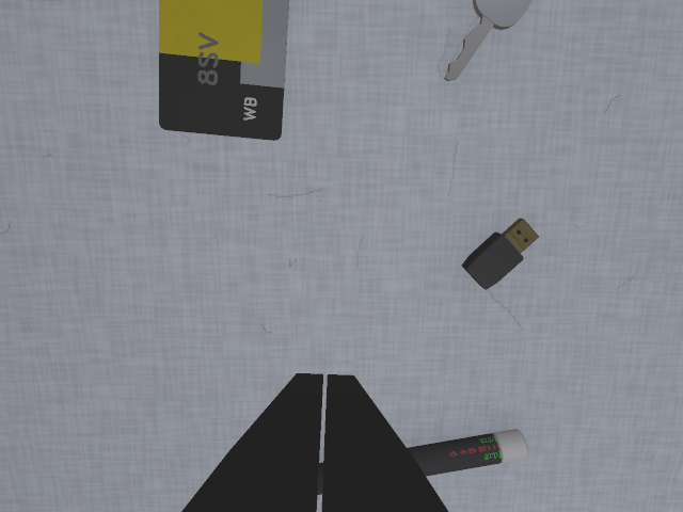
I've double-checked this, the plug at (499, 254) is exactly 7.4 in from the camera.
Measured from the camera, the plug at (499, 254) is 7.4 in away.
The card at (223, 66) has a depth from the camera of 6.9 in.
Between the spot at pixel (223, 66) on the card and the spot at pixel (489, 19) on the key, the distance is 4.5 in.
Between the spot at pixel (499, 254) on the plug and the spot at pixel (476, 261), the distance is 0.4 in.
